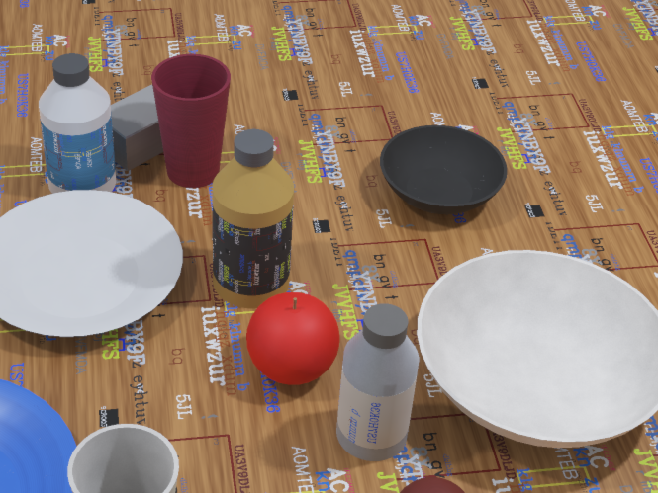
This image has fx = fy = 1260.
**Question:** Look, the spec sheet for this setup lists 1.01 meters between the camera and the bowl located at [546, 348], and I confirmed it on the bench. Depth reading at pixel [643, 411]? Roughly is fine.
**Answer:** ~0.93 meters

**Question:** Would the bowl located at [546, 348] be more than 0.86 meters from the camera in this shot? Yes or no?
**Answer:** yes

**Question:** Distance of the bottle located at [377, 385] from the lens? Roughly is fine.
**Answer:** ~0.87 meters

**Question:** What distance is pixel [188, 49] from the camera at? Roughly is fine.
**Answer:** ~1.29 meters

